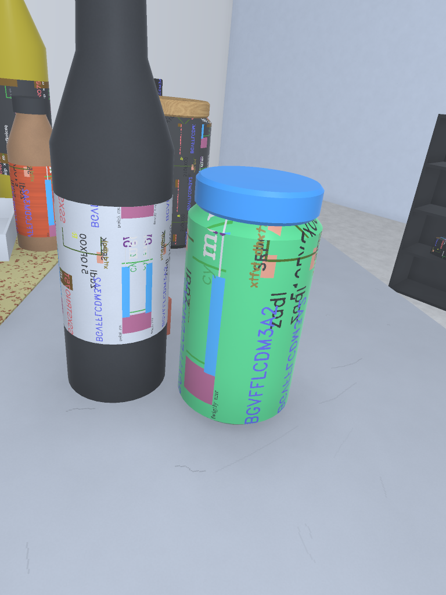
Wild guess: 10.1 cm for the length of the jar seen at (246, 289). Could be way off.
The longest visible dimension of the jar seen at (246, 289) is 13.7 cm.
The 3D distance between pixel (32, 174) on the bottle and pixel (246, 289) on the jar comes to 29.8 cm.
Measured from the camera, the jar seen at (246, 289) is 19.8 cm away.
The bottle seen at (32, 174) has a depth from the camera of 40.1 cm.
